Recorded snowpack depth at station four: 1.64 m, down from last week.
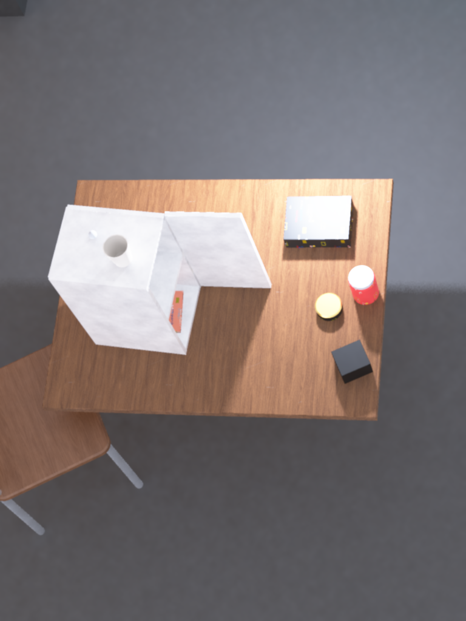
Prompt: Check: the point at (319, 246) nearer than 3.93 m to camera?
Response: nope

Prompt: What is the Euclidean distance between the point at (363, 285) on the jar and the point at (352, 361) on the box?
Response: 0.24 m

